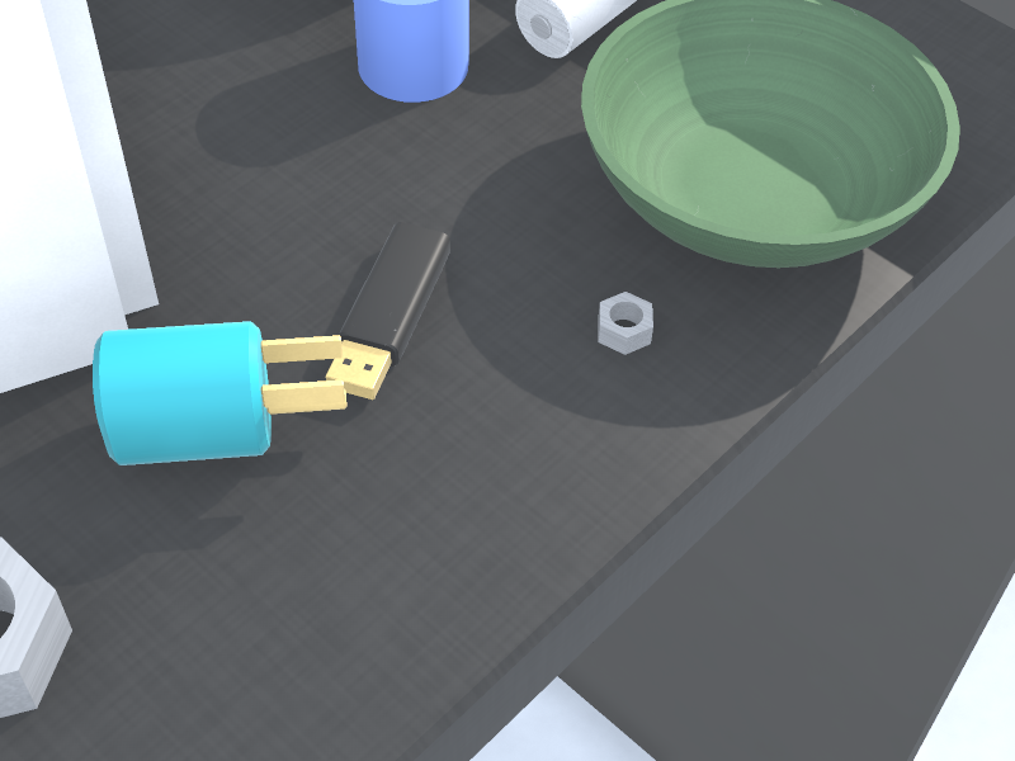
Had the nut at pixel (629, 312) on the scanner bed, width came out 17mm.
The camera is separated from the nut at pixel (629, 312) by 491mm.
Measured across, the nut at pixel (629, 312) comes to 17mm.
